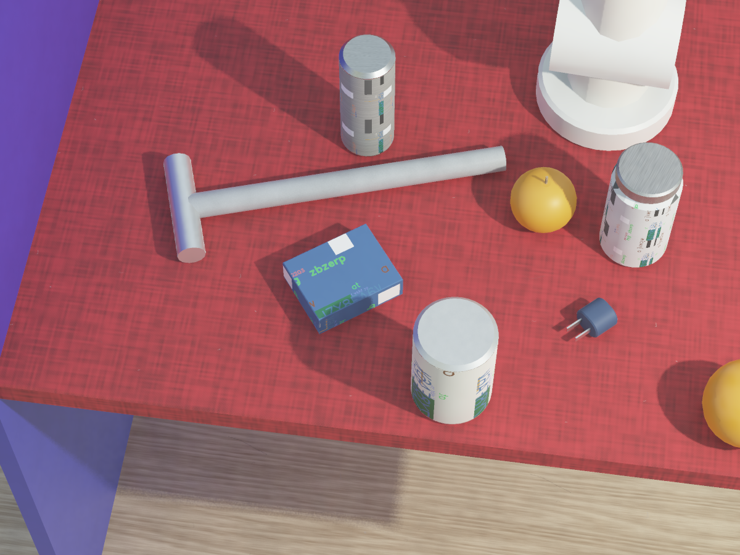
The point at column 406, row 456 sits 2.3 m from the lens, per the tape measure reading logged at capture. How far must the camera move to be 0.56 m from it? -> 1.74 m
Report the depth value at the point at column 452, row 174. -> ~1.74 m
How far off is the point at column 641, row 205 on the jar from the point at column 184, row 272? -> ~0.44 m
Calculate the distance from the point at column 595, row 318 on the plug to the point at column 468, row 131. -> ~0.26 m
